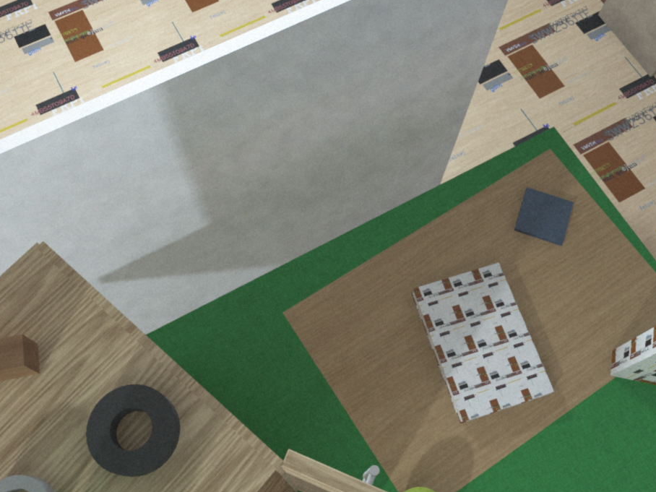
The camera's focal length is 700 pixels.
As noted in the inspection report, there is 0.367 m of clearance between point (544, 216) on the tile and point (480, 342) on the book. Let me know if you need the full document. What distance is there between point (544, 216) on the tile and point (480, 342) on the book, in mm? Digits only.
367
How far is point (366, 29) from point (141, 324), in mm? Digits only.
1342
